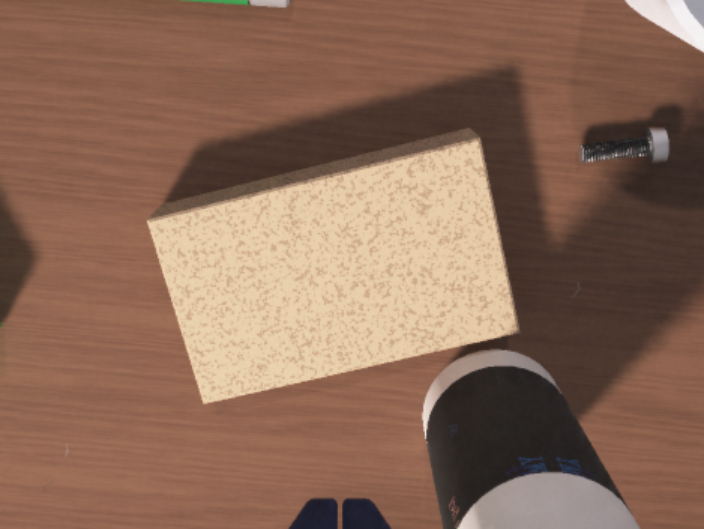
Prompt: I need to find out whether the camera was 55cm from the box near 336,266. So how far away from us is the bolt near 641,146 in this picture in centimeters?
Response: 28.4cm

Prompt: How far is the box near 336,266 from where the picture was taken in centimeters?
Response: 27.5cm

